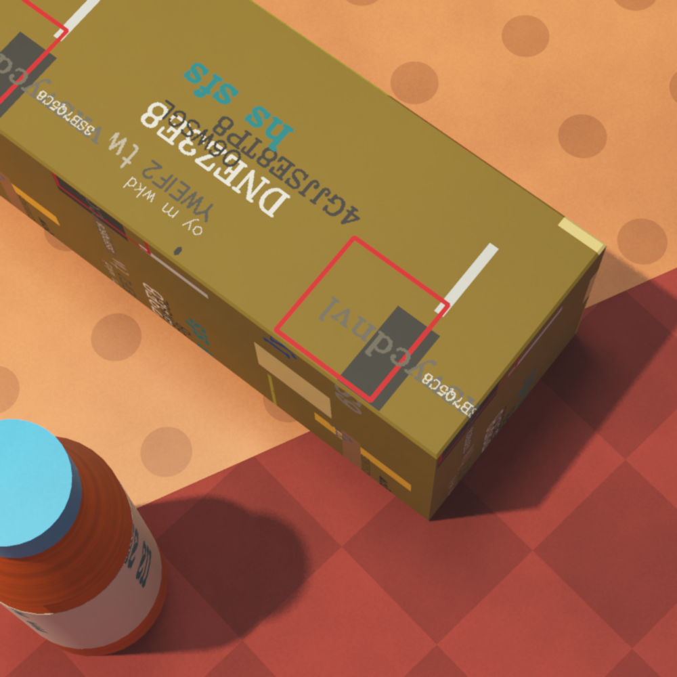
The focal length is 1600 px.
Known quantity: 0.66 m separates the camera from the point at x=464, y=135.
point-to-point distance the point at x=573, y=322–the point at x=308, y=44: 0.142 m
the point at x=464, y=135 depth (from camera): 0.66 m
